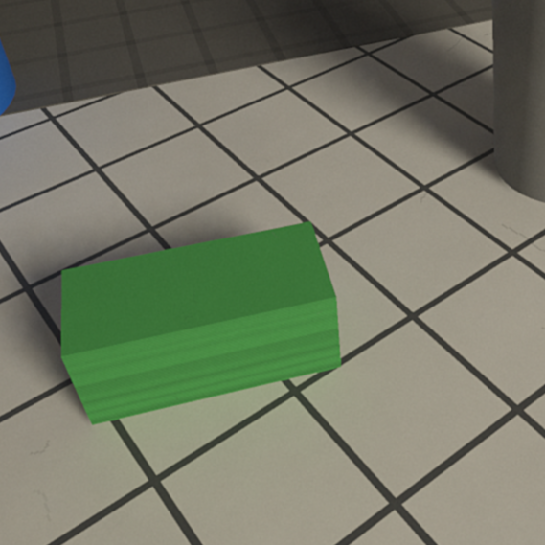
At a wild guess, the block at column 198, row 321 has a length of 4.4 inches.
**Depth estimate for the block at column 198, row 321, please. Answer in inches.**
8.2

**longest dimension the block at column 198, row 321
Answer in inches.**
2.8

